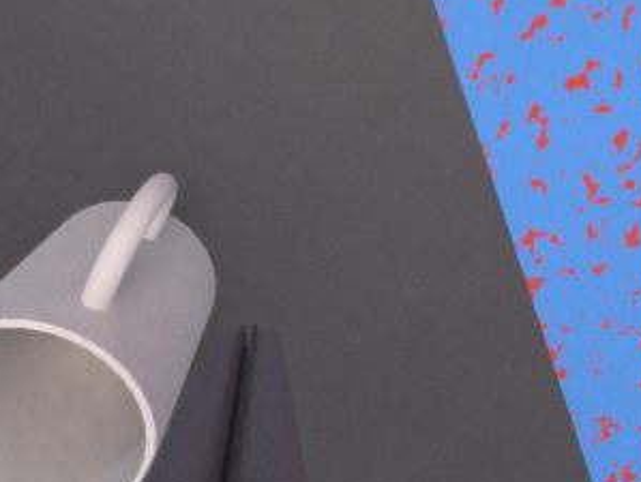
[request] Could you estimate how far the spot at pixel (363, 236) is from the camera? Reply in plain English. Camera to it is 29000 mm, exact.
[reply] It looks closer to 296 mm, so I'd double-check that 29000 mm.
